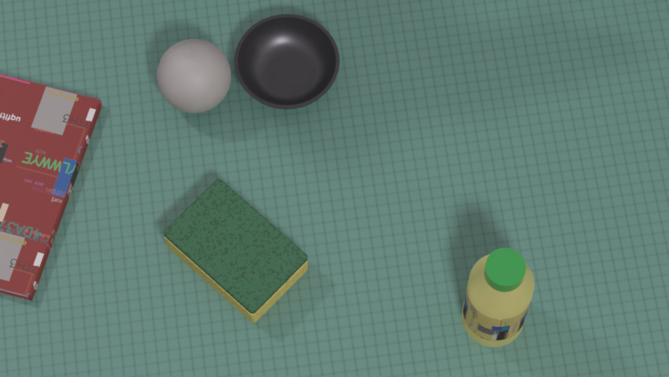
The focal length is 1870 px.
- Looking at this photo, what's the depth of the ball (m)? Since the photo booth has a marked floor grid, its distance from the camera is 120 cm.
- 1.2m
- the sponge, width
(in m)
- approximately 0.05m
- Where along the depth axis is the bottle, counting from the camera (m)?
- approximately 1.11m
